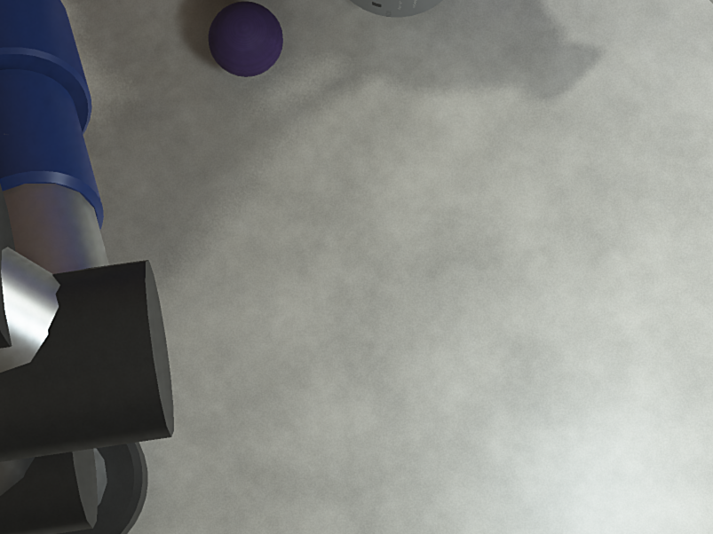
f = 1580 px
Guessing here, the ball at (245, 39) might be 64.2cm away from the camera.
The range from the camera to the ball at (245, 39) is 88.9cm.
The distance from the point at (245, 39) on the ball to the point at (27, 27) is 23.1cm.
